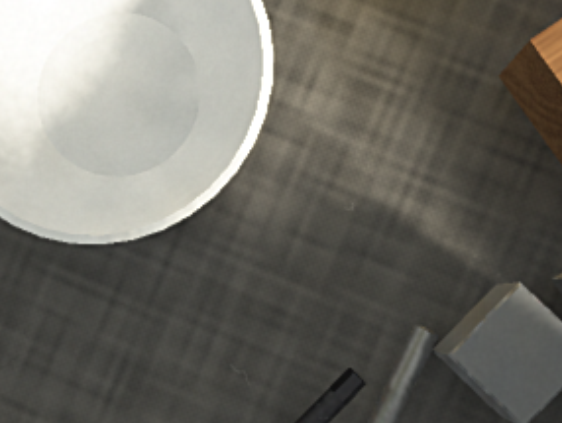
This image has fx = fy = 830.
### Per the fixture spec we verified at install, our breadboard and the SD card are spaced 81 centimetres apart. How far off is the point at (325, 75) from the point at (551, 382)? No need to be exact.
Approx. 13 centimetres.

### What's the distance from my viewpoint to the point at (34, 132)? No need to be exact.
Approx. 30 centimetres.

